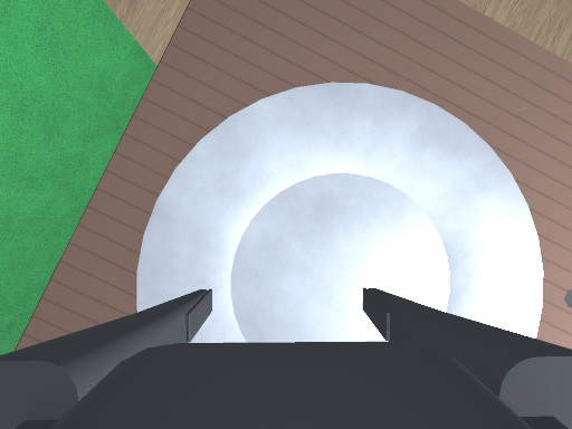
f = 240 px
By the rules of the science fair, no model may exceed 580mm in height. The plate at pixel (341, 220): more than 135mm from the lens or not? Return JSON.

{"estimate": true}

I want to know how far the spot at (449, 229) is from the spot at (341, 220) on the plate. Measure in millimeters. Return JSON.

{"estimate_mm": 75}

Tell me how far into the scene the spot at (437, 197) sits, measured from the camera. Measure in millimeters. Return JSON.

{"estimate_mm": 164}

